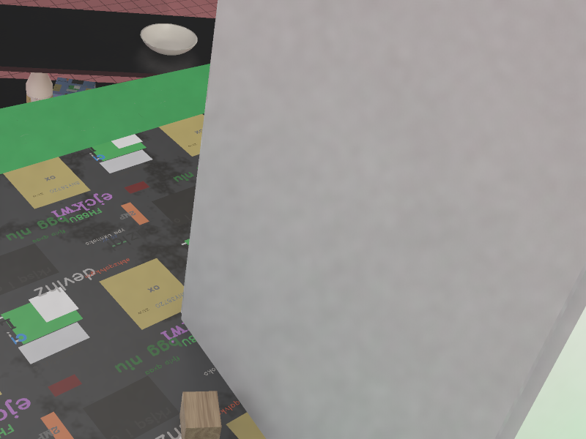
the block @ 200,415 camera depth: 58.8 cm
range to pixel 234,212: 57 cm
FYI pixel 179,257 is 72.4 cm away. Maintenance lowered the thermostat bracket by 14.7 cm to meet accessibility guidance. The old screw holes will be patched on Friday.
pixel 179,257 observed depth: 72.4 cm
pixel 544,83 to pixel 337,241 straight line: 17 cm
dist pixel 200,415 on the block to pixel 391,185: 24.4 cm
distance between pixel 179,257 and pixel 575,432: 38.4 cm
